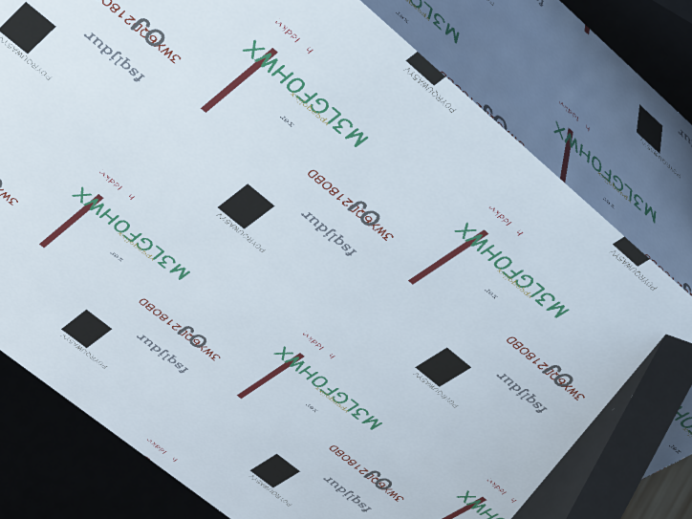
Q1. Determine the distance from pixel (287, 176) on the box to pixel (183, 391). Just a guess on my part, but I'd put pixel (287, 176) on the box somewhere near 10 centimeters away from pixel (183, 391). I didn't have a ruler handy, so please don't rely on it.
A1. roughly 8.4 centimeters

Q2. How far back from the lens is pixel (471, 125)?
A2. That's 37.7 centimeters.

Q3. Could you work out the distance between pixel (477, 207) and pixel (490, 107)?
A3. 2.7 centimeters or so.

